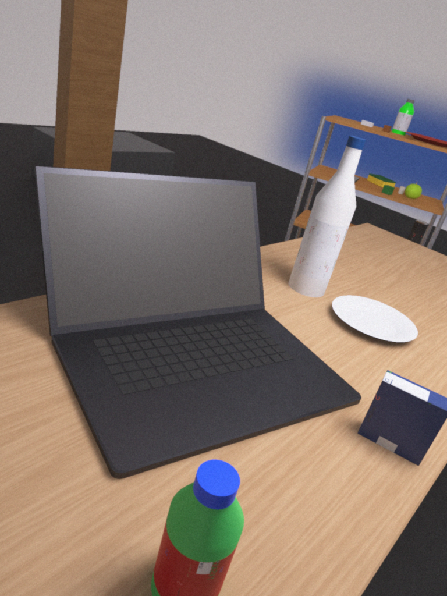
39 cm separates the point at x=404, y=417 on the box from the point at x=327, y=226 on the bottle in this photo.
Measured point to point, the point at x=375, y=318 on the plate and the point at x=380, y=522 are 45 cm apart.
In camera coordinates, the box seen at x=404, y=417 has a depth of 51 cm.
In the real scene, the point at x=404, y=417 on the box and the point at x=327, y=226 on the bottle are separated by 39 cm, point to point.
